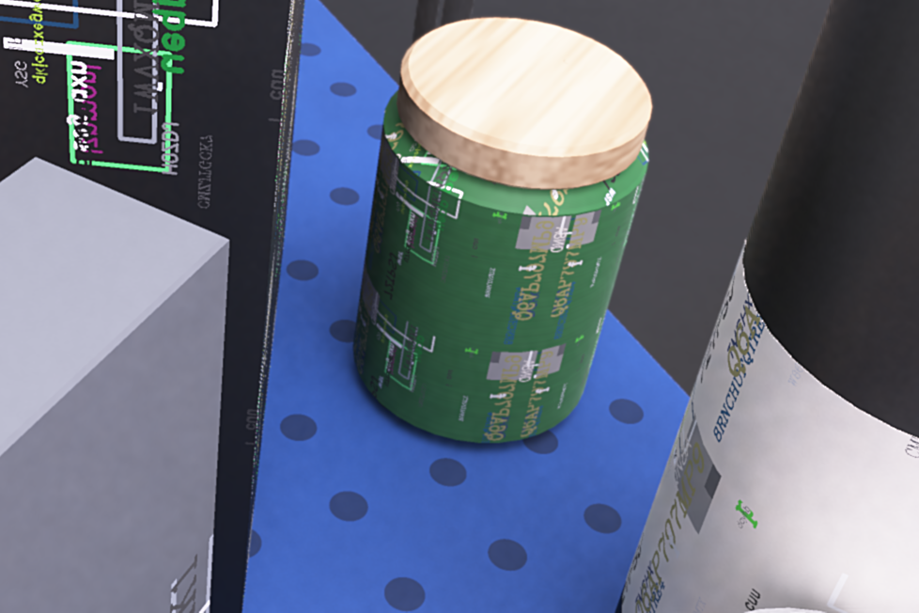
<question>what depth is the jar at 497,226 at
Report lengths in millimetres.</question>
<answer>388 millimeters.</answer>
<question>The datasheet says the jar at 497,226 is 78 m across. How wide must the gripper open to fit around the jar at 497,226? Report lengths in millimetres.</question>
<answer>It looks closer to 78 millimeters, so I'd double-check that 78 m.</answer>
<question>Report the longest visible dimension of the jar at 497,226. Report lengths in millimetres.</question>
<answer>136 millimeters.</answer>
